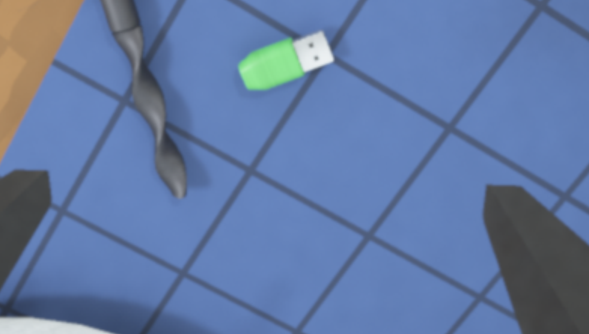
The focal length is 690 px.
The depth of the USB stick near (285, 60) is 25.1 centimetres.
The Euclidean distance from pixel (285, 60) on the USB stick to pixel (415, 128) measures 6 centimetres.
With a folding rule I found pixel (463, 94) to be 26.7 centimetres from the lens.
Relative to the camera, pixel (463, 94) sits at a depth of 26.7 centimetres.
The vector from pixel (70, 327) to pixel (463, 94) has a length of 18.4 centimetres.
